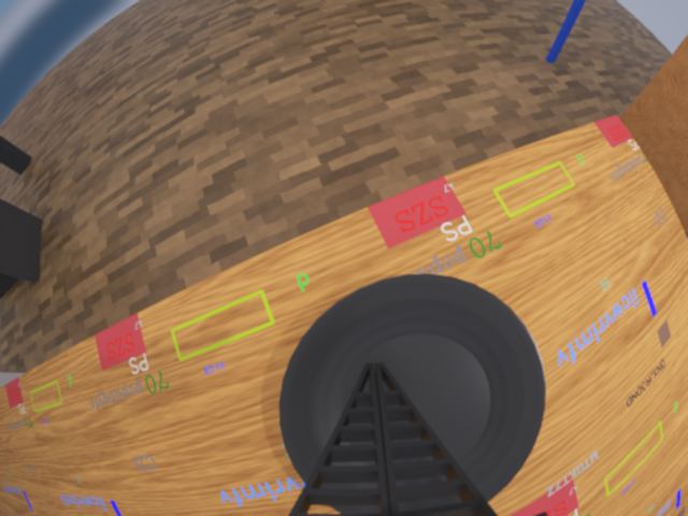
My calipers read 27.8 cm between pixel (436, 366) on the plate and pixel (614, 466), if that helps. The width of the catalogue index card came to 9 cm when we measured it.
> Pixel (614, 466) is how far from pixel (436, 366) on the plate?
27.8 cm
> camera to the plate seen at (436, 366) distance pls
24 cm
